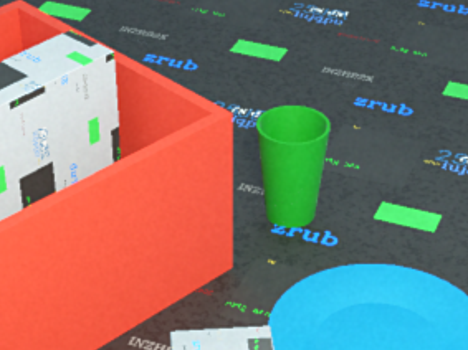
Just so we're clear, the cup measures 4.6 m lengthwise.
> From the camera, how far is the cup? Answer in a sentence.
It's roughly 49.2 inches from the lens.
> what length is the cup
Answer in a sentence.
It looks closer to 4.6 inches, so I'd double-check that 4.6 m.
